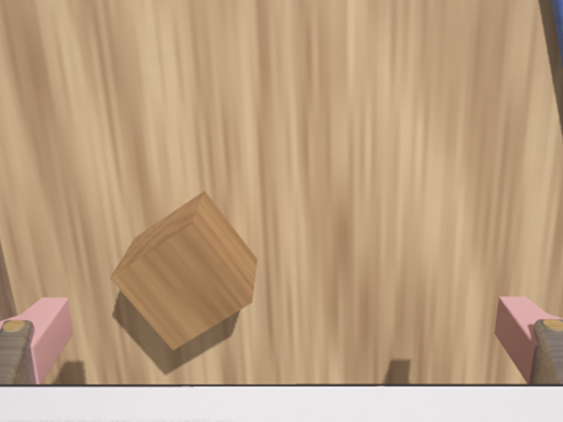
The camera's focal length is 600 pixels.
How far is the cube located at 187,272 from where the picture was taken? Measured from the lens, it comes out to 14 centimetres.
It's 14 centimetres away.
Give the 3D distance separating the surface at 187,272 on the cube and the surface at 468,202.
I get 8 centimetres.
